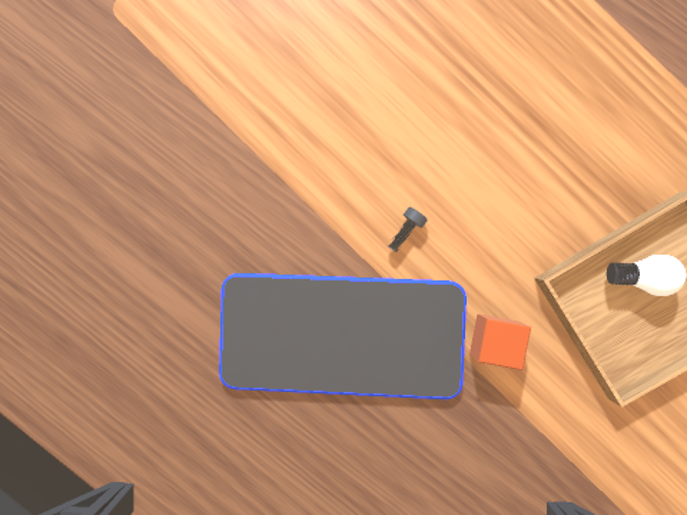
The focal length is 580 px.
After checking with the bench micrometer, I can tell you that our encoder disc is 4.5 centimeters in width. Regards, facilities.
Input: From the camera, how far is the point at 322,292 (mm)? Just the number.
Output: 377
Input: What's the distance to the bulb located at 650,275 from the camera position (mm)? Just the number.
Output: 360
